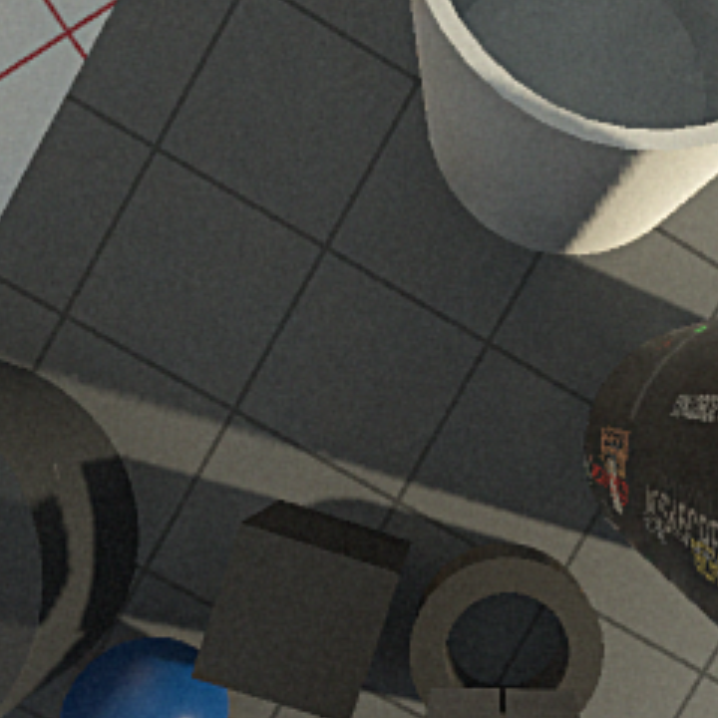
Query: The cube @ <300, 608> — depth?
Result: 17.4 centimeters
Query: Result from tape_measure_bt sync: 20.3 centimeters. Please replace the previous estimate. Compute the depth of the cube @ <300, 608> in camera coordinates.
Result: 20.3 centimeters
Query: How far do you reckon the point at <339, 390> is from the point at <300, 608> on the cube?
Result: 7.2 centimeters
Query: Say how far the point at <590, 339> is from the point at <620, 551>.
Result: 6.9 centimeters
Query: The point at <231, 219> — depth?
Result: 25.5 centimeters
